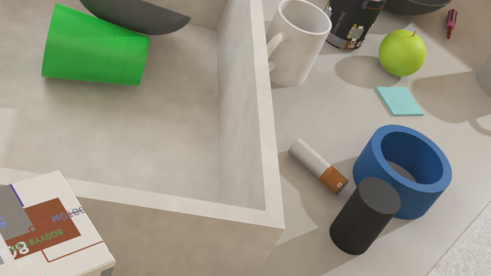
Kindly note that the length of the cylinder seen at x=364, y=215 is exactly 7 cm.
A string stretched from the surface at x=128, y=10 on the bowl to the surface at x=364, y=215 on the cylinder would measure 26 cm.
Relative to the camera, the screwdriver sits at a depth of 90 cm.
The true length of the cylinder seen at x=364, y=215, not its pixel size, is 7 cm.
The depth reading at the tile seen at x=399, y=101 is 72 cm.
